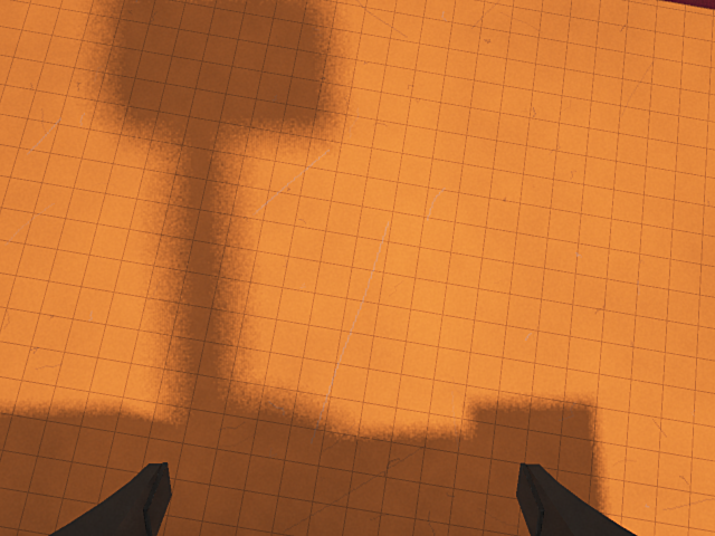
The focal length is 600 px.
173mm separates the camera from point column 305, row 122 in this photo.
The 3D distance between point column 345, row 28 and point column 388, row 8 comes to 15mm.
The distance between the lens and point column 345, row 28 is 180mm.
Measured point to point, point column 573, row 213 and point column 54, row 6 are 163mm apart.
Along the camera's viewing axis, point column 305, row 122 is 173mm out.
